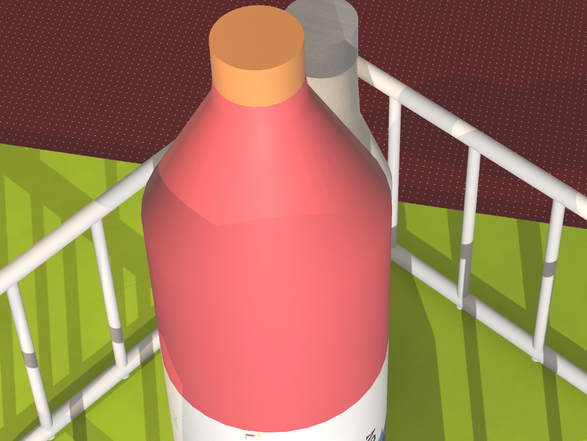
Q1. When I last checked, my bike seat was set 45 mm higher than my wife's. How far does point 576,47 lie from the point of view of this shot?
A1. It's roughly 1939 mm from the lens.

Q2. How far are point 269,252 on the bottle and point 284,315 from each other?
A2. About 25 mm, straight-line.

